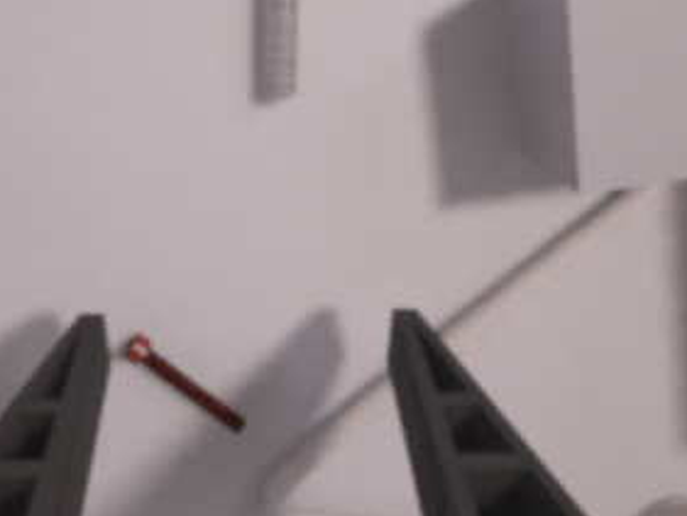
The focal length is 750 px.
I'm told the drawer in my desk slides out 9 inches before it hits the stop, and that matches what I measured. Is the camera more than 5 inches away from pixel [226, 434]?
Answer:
Yes.
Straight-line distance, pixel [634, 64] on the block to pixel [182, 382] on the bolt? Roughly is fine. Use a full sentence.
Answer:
Going straight from pixel [634, 64] on the block to pixel [182, 382] on the bolt covers 4 inches.
